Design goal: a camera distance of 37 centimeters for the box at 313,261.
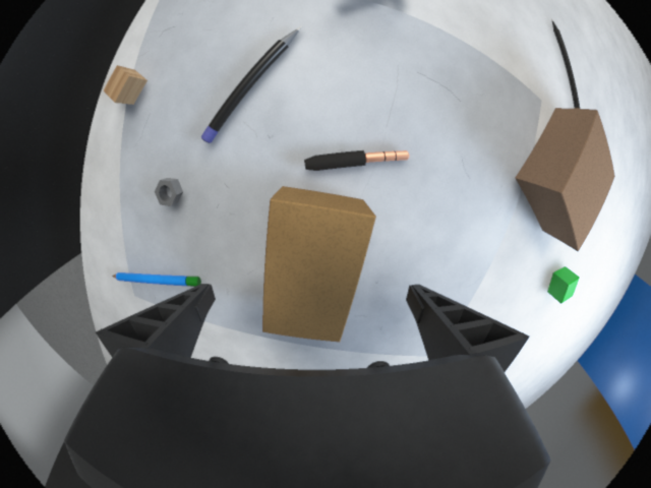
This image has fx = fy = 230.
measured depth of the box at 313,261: 13 centimeters
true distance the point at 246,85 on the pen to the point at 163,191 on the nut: 10 centimeters
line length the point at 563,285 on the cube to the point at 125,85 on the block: 47 centimeters
